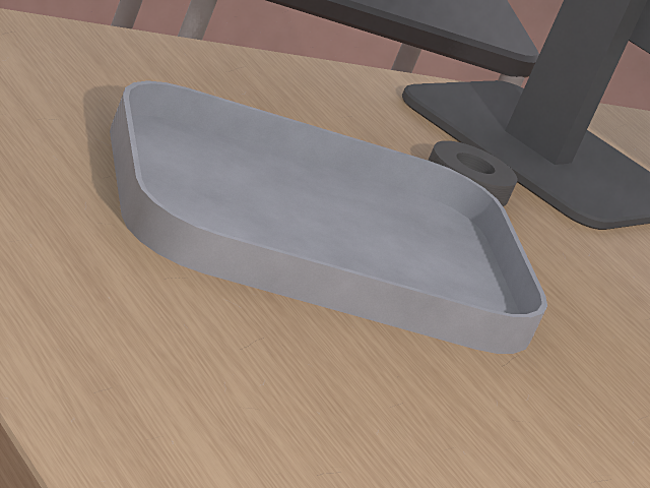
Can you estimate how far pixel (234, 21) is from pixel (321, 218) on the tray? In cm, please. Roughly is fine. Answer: Approximately 231 cm.
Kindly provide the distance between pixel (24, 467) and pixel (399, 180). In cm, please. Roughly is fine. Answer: Approximately 59 cm.
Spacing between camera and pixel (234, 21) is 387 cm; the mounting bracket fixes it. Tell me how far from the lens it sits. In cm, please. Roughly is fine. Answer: 387 cm.
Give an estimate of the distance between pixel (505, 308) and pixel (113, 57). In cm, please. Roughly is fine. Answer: Approximately 37 cm.
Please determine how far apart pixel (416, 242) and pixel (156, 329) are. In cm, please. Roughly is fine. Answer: Approximately 31 cm.
